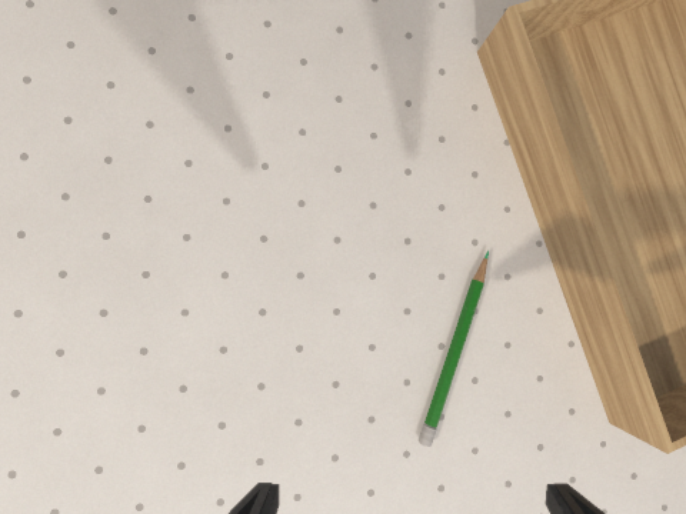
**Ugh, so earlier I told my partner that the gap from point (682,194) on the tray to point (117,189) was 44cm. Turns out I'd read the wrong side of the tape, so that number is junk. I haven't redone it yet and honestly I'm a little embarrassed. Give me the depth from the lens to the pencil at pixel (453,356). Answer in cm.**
22.2 cm

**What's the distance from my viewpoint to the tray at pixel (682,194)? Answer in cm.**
23.5 cm

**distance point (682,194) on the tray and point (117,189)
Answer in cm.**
31.1 cm

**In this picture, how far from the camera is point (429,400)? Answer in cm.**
22.7 cm

